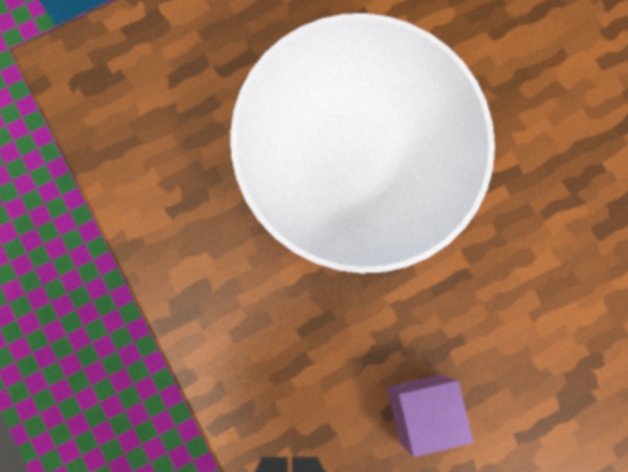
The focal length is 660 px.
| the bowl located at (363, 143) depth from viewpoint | 426 millimetres |
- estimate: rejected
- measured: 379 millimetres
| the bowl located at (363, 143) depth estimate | 379 millimetres |
